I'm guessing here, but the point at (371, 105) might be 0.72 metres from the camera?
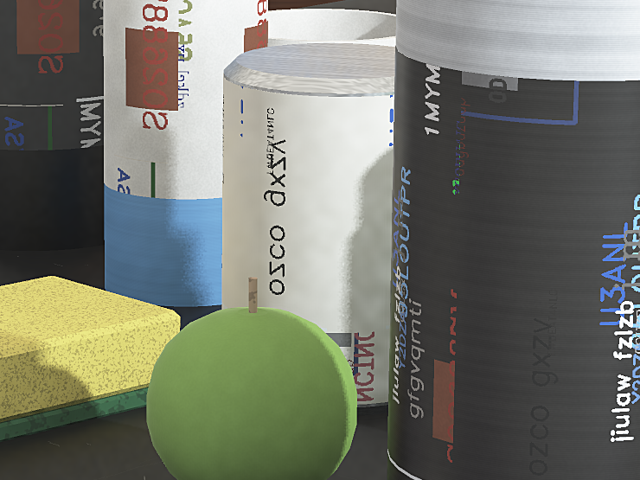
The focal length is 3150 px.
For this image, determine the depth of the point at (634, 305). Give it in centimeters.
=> around 75.1cm
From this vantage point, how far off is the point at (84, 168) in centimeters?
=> around 122.3cm
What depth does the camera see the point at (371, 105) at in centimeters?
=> around 98.4cm
